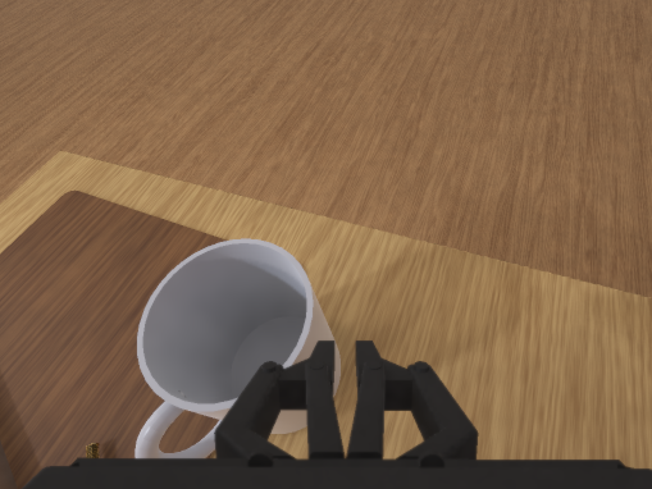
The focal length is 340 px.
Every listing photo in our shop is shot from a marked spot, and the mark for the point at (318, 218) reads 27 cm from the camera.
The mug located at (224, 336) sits 19.8 cm from the camera.
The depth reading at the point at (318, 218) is 27 cm.
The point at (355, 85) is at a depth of 149.2 cm.
